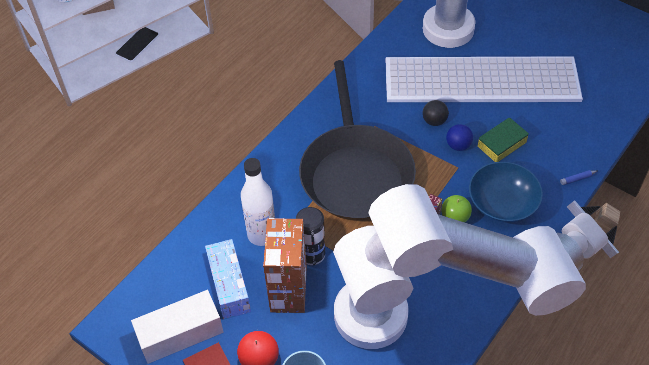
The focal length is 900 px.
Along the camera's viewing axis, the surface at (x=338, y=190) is 1.9m out.
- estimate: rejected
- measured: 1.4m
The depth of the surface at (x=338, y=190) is 1.4m.
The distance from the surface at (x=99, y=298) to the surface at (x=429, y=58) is 0.8m.
